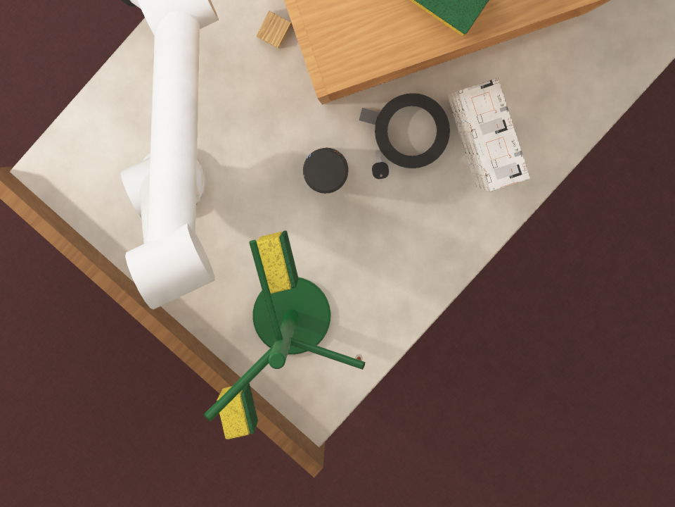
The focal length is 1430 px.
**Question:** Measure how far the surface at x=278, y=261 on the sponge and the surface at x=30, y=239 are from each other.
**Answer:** They're about 1.22 m apart.

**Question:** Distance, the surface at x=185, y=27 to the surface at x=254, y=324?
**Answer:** Roughly 0.51 m in a straight line.

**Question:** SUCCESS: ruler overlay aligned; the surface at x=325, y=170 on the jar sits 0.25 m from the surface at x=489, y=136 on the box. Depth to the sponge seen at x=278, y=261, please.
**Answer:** It's 1.88 m away.

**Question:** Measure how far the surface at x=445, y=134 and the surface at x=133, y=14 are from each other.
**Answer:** It comes to 1 m.

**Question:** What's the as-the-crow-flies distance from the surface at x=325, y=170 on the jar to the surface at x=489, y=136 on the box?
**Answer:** It comes to 0.25 m.

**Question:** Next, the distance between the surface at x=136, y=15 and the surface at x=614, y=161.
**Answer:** It comes to 1.03 m.

